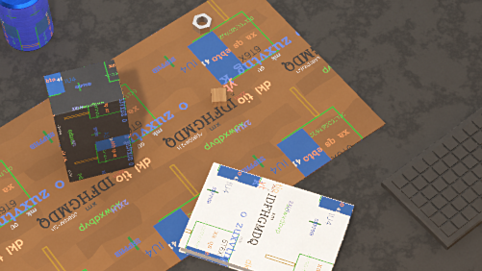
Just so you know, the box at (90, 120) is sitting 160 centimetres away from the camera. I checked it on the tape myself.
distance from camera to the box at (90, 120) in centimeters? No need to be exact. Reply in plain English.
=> Relative to the camera, the box at (90, 120) sits at a depth of 160 centimetres.
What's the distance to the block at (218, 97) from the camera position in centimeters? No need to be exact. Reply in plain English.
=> The block at (218, 97) sits 176 centimetres from the camera.
